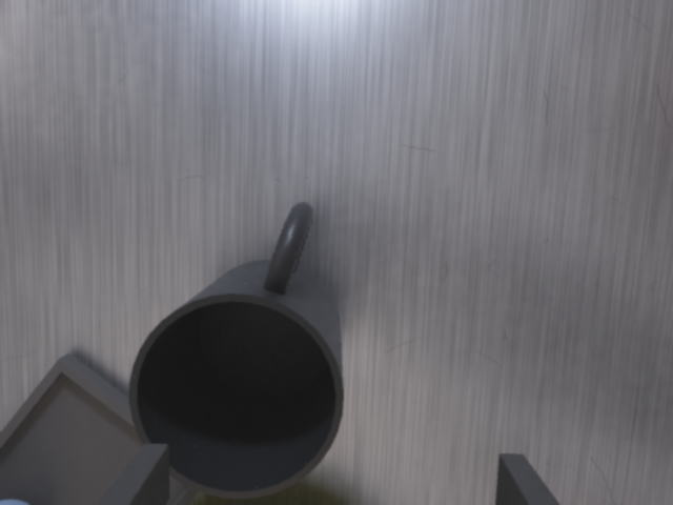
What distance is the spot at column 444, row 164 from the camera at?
about 26.6 cm
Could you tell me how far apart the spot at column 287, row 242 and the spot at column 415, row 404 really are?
about 14.4 cm
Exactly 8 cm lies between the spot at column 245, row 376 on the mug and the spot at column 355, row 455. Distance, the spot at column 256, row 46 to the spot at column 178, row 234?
about 10.9 cm
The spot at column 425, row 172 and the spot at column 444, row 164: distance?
about 1.1 cm
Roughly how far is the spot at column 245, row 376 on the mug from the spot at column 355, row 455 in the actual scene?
8 cm
